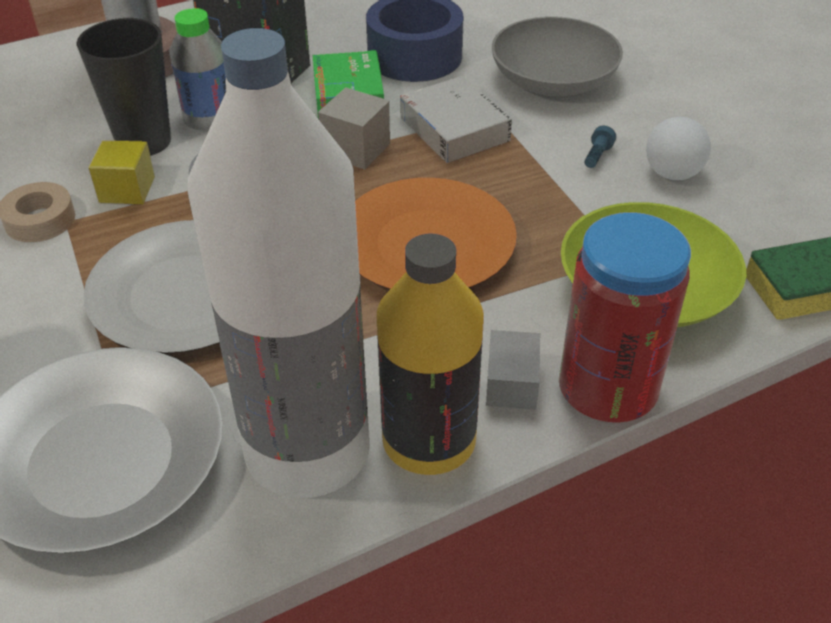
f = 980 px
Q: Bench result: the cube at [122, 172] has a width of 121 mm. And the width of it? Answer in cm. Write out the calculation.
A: Physical size ≈ 12.1 cm (your figure)
Answer: 12.1 cm
